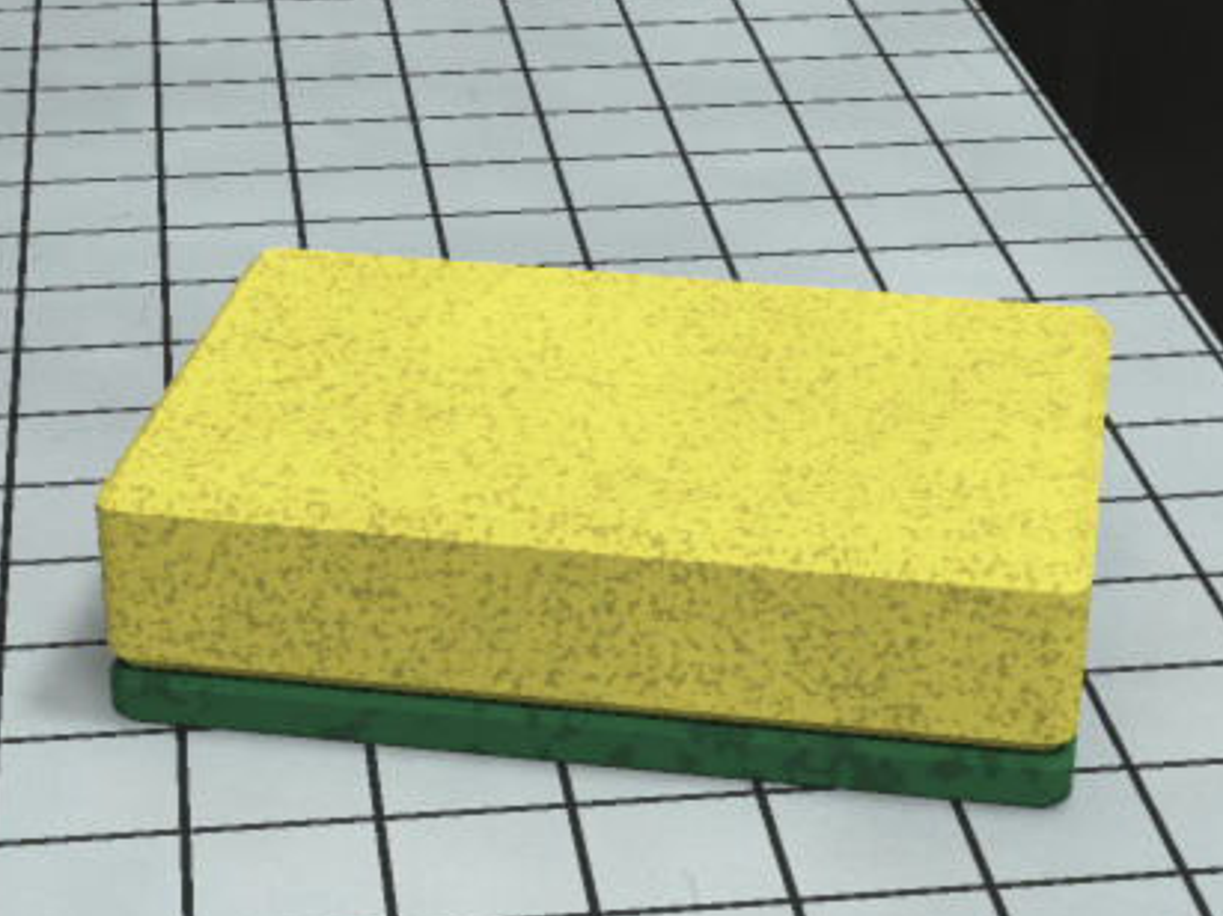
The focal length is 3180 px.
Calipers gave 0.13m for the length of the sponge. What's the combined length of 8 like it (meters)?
Going by the figure you gave, it's 1.04m.
